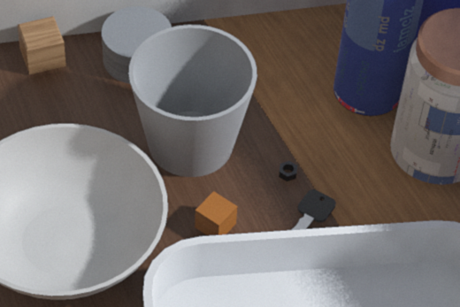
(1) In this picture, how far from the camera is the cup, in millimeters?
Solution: Roughly 1006 mm.
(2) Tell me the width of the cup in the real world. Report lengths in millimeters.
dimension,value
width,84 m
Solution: Roughly 84 mm. The 84 m figure must have the wrong number or unit.
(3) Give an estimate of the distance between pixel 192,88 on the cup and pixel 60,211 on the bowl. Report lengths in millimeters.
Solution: Roughly 138 mm.
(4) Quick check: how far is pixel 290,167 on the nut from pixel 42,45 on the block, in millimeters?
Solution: Roughly 212 mm.
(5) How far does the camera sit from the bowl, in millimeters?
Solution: Roughly 965 mm.
